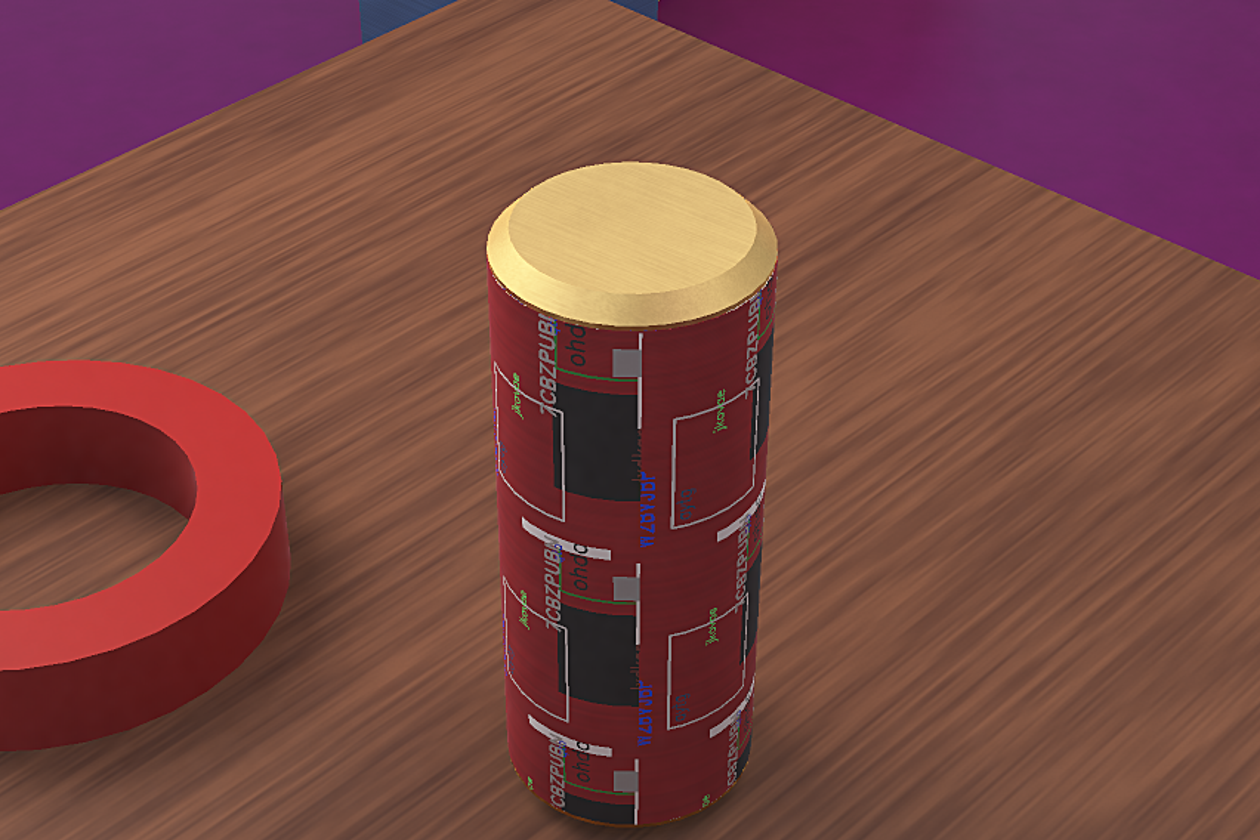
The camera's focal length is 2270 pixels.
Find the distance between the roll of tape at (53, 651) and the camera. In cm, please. About 48.7 centimetres.
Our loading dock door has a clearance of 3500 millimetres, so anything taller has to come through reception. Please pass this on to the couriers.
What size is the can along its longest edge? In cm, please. Probably 13.8 centimetres.
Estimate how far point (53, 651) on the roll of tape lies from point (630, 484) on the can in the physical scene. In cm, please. Close to 14.6 centimetres.
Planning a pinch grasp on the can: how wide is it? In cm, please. 5.1 centimetres or so.
